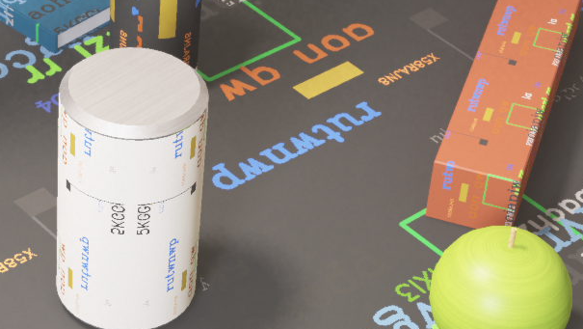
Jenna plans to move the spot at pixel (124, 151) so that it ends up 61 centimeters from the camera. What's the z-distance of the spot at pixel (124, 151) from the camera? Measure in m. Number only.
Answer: 0.802
